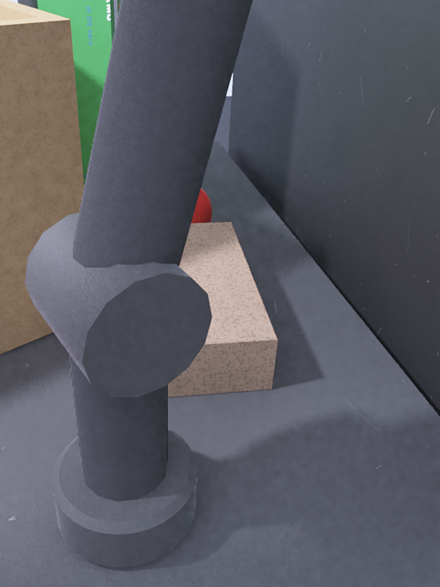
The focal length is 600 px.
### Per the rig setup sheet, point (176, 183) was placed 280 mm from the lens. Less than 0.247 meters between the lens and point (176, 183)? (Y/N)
N

